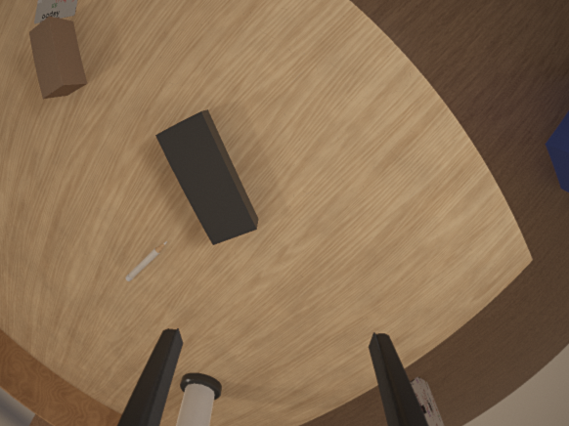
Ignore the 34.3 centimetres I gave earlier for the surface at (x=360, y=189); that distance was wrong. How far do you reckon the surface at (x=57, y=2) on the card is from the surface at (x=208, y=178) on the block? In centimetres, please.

35.2

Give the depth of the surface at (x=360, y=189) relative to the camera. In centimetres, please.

35.7

